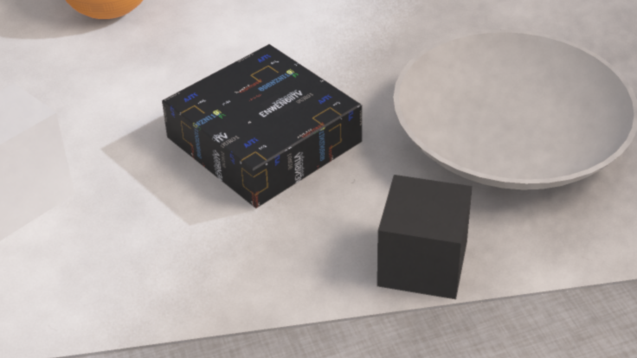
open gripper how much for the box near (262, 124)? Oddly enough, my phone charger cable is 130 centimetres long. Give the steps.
Depth ≈ 58.5 cm
Opposite edges: (198, 161), (325, 81)
Size in the image = √((325 - 198)² + (161 - 81)²) = 150 px
Focal length ≈ 1060 px
True size = depth · size in the image / focal length = 58.5 · 150 / 1060 = 8.3 cm
